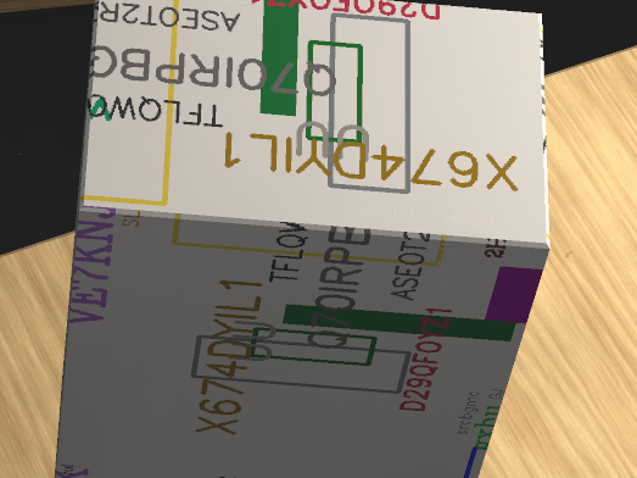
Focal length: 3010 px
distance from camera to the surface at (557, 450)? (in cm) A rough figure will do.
77

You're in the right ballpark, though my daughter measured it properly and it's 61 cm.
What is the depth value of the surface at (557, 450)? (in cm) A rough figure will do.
61

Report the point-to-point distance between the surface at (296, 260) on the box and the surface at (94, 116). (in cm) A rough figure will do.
4

